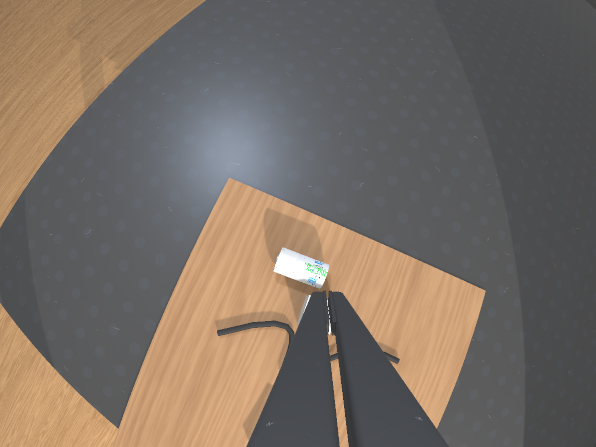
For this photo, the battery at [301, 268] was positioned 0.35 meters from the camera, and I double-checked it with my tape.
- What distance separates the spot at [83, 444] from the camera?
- roughly 0.84 meters
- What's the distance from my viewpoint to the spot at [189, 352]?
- roughly 0.344 meters
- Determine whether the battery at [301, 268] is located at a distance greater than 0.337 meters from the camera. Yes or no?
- yes
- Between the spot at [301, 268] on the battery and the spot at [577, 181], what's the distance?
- roughly 0.533 meters
